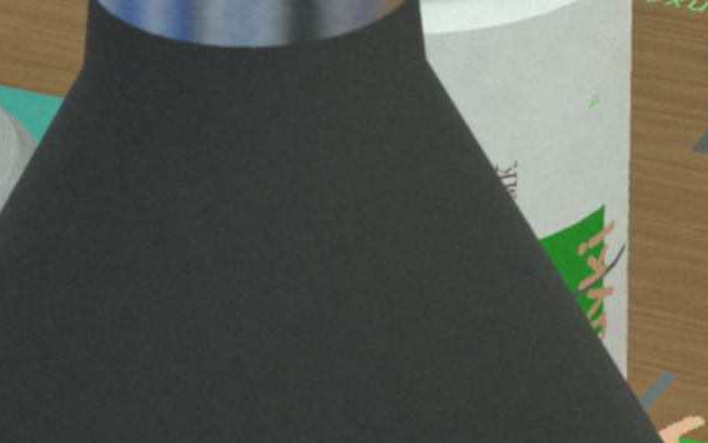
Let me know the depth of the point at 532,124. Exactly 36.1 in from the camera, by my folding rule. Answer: 36.1 in.
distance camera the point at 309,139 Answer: The depth is 20.8 in.
